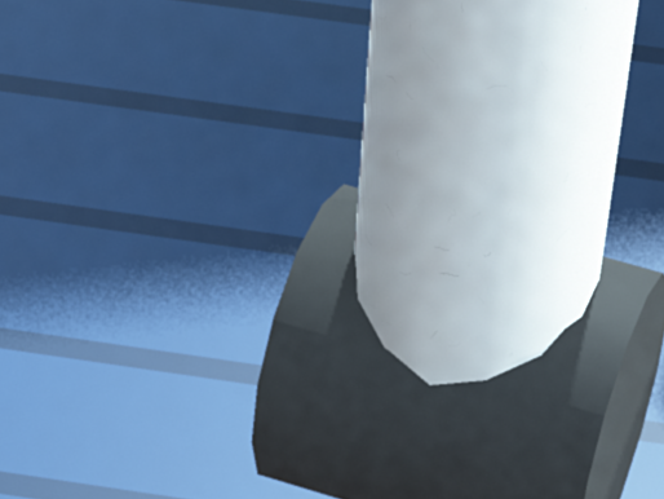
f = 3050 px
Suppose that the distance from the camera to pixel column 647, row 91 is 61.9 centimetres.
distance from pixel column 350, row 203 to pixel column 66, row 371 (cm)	19.8
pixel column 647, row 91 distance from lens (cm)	61.9
